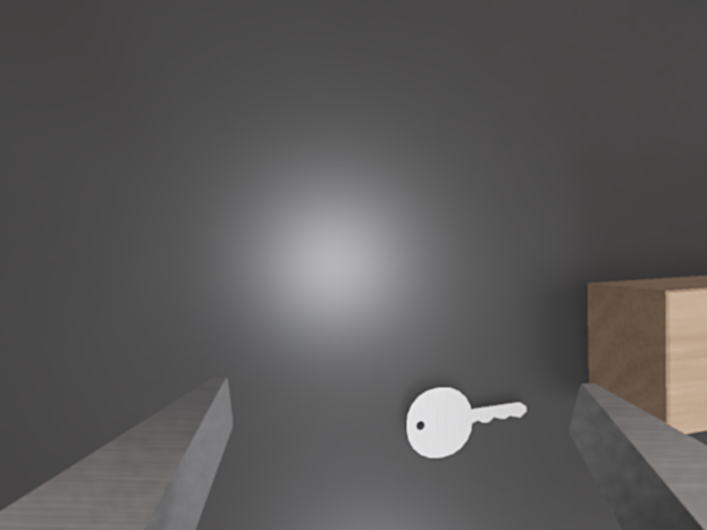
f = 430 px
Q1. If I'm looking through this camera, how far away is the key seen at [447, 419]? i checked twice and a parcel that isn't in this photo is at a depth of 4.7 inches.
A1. 6.7 inches

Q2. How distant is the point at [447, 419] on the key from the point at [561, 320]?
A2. 2.6 inches

